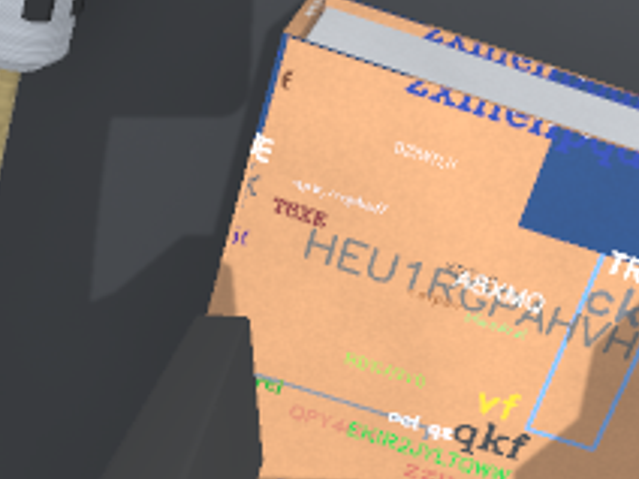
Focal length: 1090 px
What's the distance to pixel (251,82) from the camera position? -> ~0.172 metres
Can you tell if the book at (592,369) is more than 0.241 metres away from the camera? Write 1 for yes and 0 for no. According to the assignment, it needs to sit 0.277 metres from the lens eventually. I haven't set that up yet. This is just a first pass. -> 0
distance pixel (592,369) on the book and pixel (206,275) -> ~0.068 metres
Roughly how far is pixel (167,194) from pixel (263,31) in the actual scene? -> ~0.034 metres
